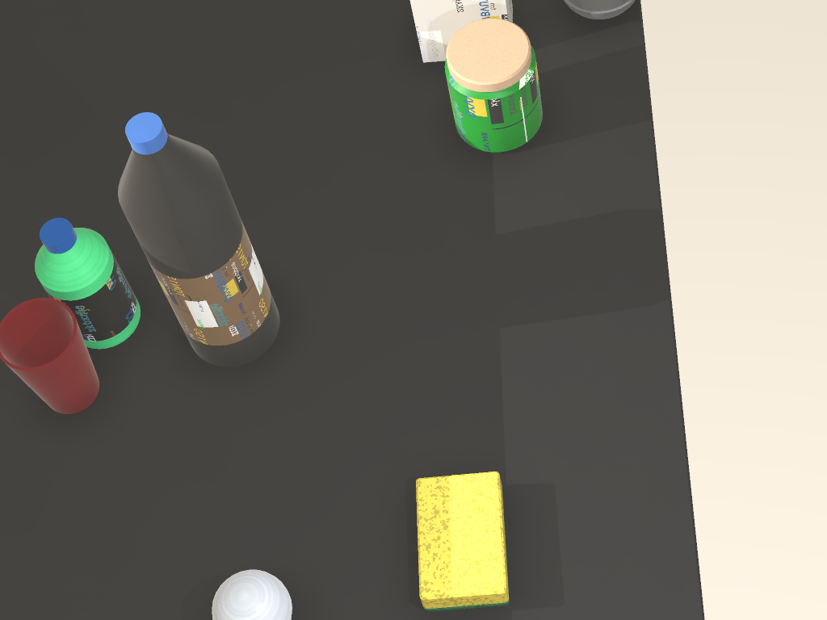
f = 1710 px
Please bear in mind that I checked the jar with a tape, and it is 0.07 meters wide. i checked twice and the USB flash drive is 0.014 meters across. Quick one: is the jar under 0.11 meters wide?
Yes.

